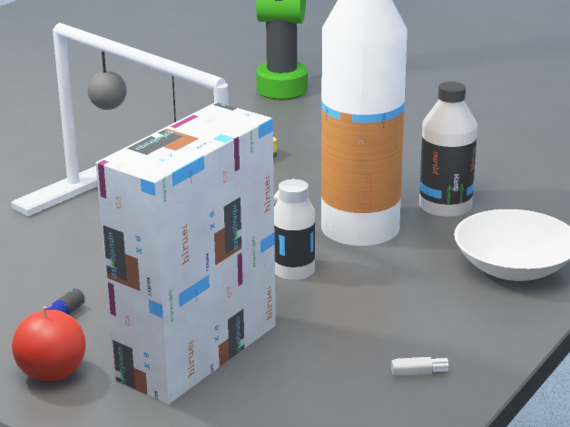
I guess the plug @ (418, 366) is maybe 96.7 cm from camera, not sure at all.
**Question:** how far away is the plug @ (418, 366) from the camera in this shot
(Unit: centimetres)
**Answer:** 117.4 cm

